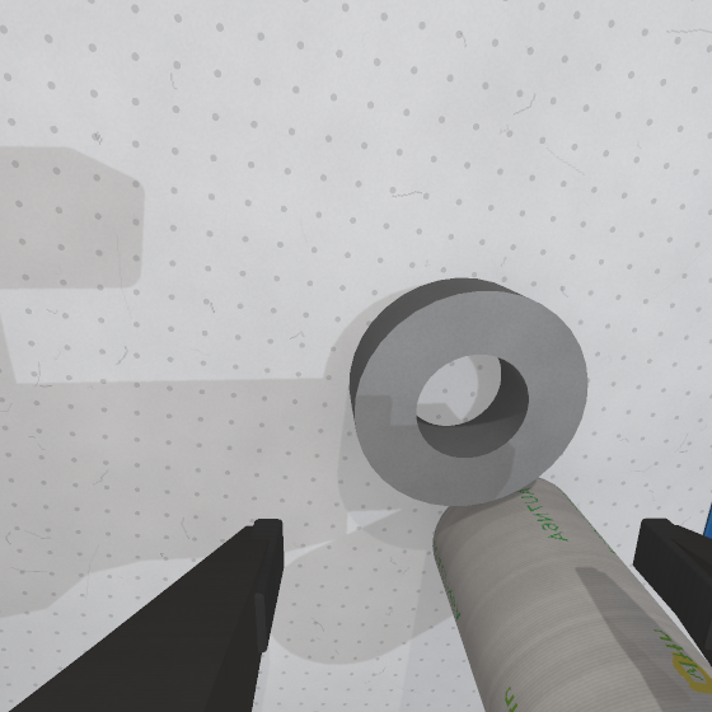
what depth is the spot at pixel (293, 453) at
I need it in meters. I'd estimate 0.142 meters.
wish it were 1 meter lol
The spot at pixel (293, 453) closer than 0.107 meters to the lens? Nope.
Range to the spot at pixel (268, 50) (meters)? It's 0.103 meters away.
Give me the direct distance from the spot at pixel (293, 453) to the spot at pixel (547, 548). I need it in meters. ~0.079 meters
